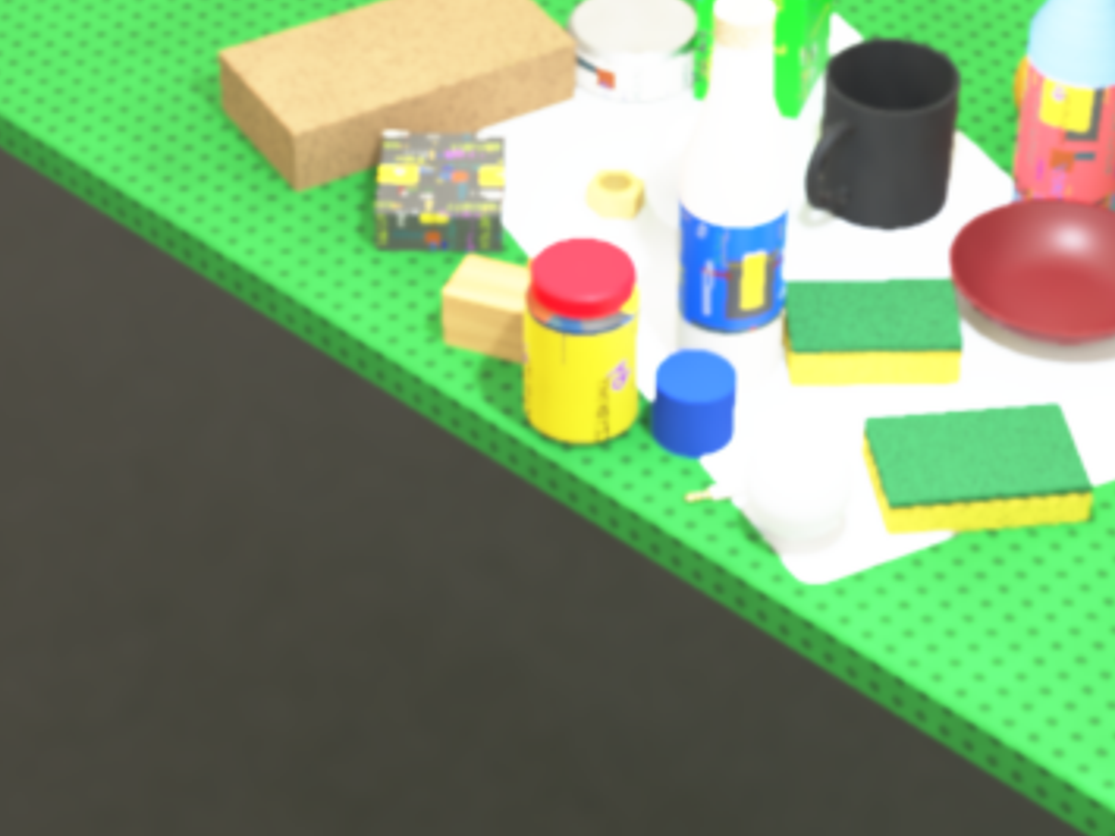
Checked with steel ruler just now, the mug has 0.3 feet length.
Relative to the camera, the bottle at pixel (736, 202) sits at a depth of 4.2 feet.
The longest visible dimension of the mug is 0.3 feet.
